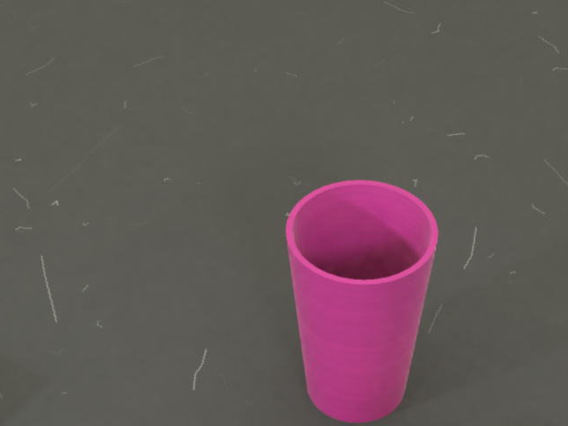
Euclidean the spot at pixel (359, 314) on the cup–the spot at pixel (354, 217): 6.4 cm
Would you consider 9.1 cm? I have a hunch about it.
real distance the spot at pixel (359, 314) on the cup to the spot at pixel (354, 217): 6.4 cm
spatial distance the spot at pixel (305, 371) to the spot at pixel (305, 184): 16.3 cm
